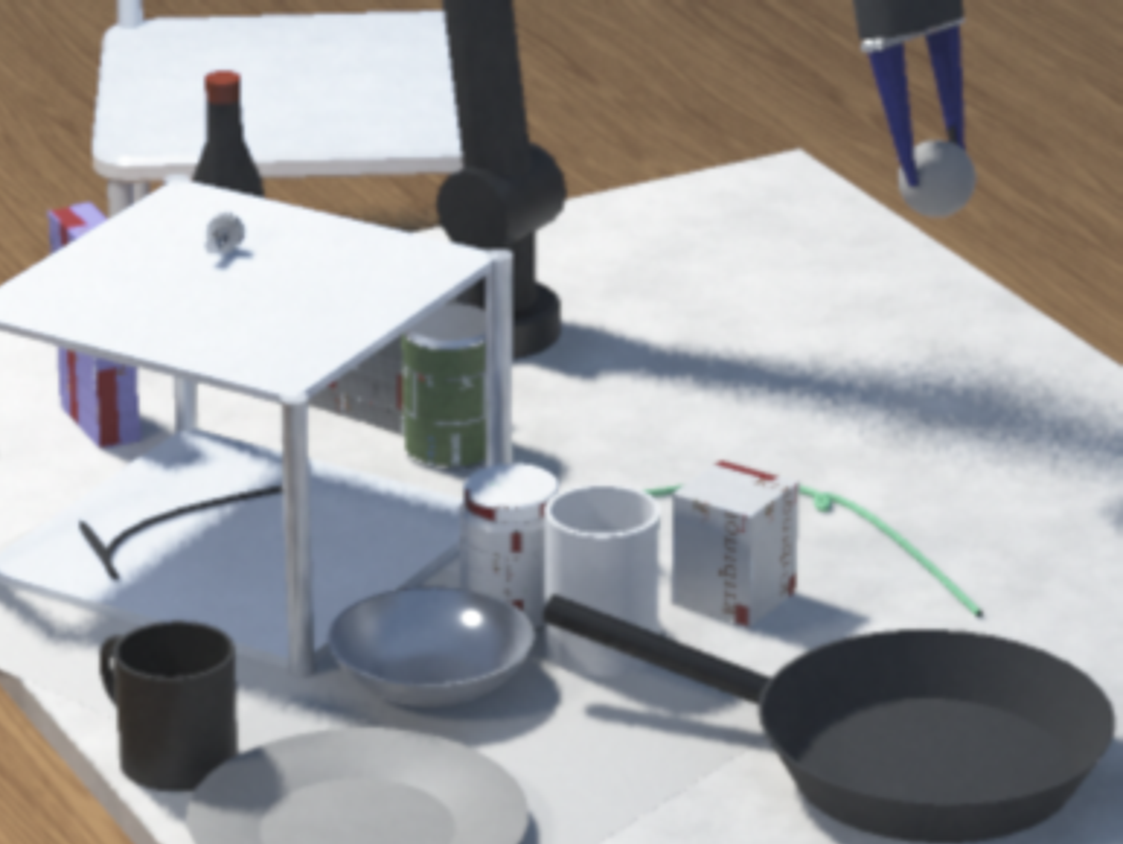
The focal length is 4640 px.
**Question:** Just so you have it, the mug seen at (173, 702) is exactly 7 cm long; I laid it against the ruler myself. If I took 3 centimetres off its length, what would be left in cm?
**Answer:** 4 centimetres

